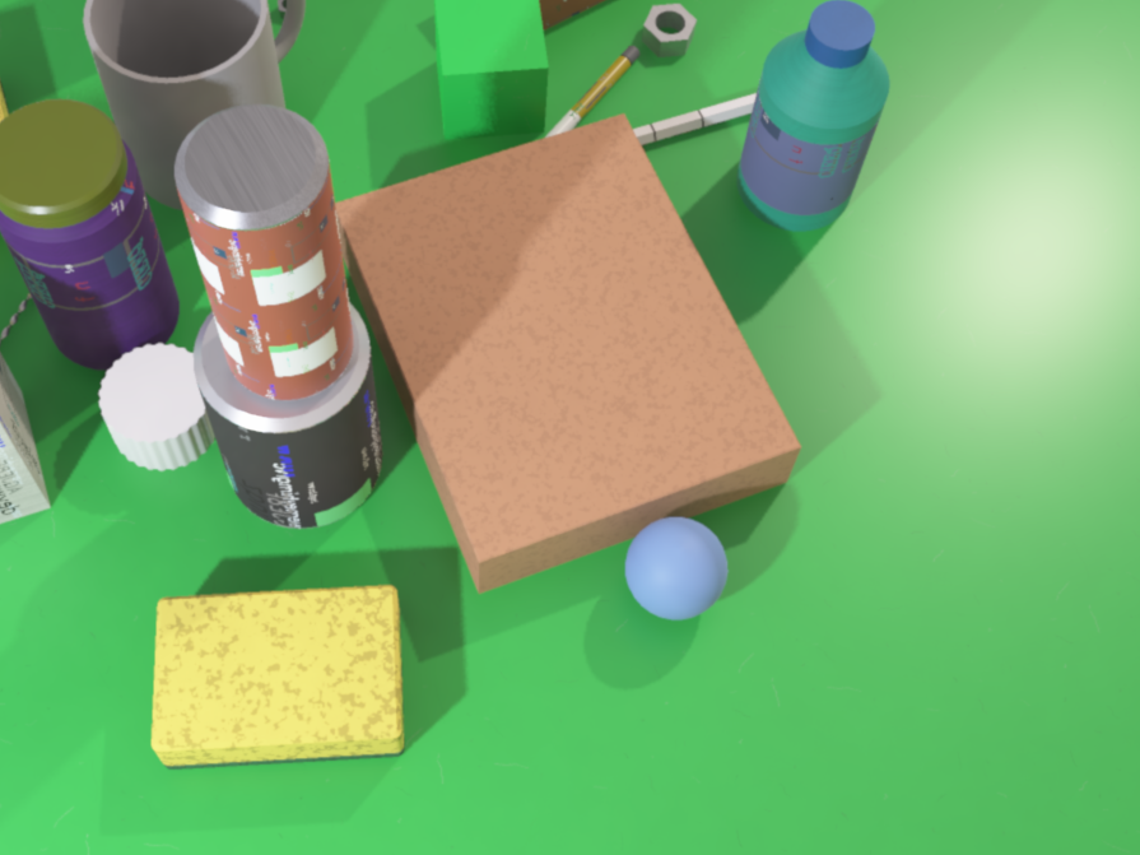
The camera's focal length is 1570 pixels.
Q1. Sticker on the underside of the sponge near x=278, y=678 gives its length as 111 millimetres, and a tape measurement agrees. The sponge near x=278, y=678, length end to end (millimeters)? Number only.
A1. 111

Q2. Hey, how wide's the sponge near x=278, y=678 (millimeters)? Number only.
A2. 77

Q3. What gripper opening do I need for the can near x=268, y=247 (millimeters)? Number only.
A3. 54

